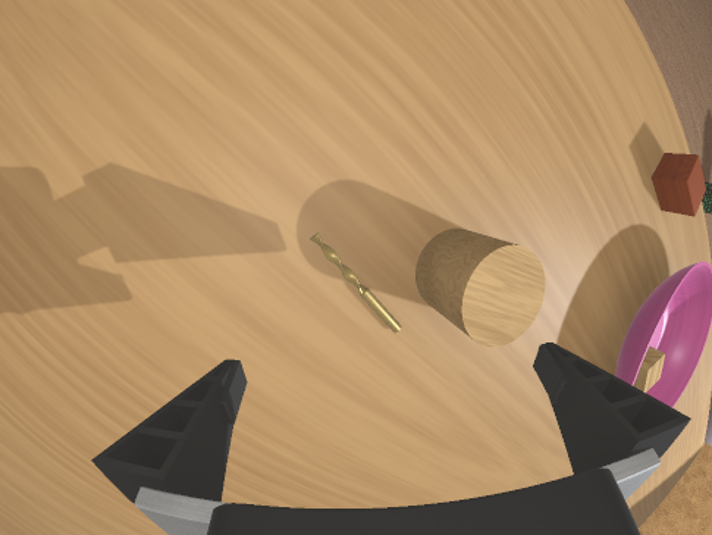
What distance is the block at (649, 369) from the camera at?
about 20.9 centimeters
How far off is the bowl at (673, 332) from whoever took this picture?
about 25.2 centimeters
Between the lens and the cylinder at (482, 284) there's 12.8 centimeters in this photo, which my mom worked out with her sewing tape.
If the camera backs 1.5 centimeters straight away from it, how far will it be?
14.3 centimeters
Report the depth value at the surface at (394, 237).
about 16.4 centimeters
